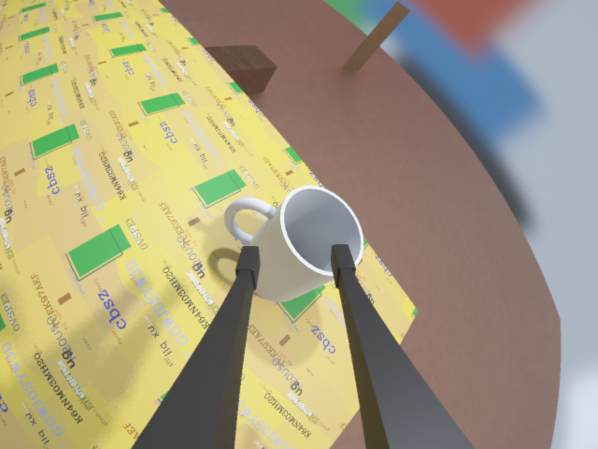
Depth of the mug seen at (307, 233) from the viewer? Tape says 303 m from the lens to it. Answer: About 303 millimetres, going by the photo. Is 303 m a typo?
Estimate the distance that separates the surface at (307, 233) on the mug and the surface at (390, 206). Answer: 1517 millimetres
